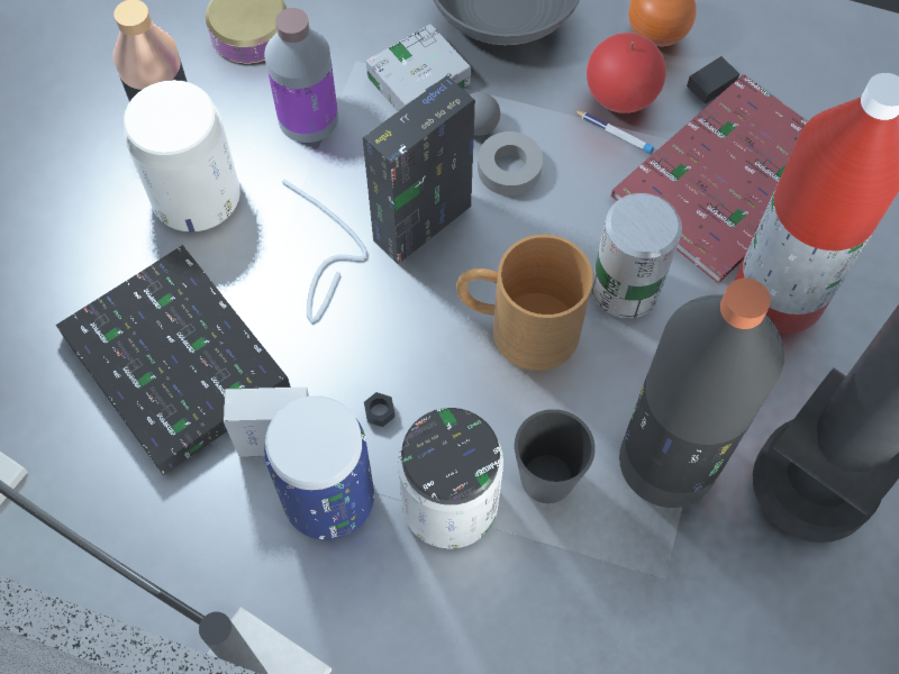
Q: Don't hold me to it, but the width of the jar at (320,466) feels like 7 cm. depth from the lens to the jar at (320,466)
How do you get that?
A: Actual size ≈ 7.6 cm
Opposite edges: (274, 483), (367, 452)
Apparent size = sqrt((367 - 274)^2 + (483 - 452)^2) = 98 px
Focal length ≈ 1200 px
Distance from the camera = focal length * actual size / apparent size = 1200 * 7.6 / 98 = 93.1 cm
